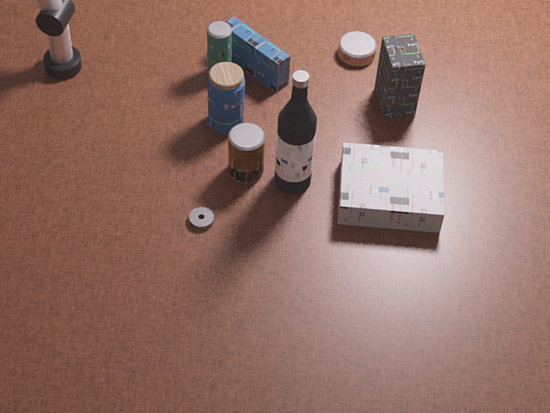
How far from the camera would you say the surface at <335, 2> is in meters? 2.63 meters
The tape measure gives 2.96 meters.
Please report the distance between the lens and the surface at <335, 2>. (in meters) 2.96 meters
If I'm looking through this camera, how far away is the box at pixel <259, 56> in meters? 2.7 meters
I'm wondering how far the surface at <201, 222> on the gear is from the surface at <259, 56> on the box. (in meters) 0.48 meters
